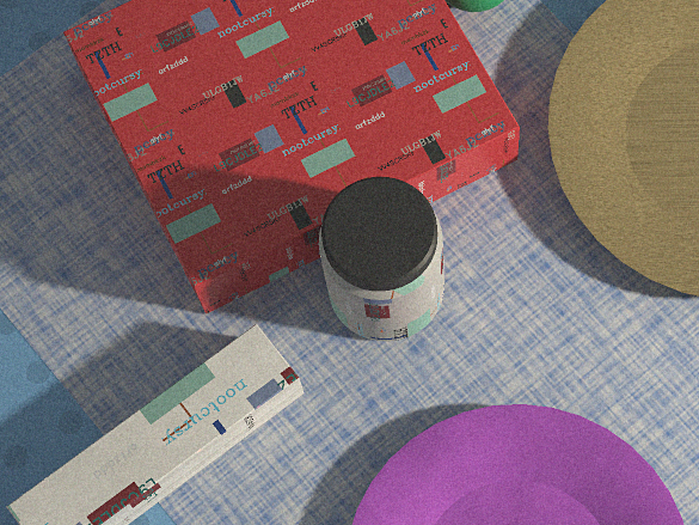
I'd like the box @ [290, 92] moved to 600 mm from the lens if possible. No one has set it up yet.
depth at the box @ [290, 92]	1156 mm
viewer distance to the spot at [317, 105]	1152 mm
